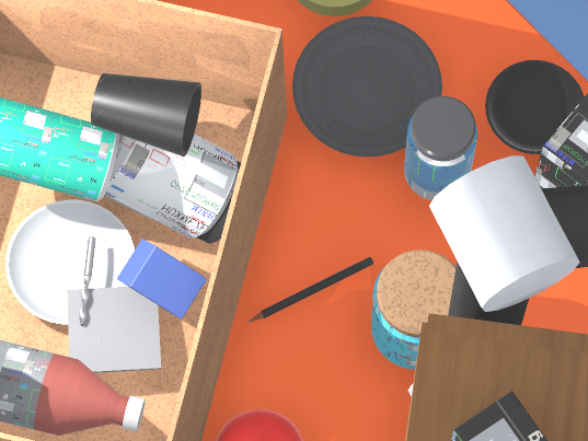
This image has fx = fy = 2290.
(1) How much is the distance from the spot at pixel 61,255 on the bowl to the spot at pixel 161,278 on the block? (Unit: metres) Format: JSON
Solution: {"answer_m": 0.12}
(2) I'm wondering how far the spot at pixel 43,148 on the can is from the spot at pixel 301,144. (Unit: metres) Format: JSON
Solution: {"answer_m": 0.3}
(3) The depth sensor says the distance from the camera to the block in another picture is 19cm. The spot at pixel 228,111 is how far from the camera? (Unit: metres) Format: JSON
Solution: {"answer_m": 2.18}
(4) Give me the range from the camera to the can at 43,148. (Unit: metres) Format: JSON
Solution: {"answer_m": 1.97}
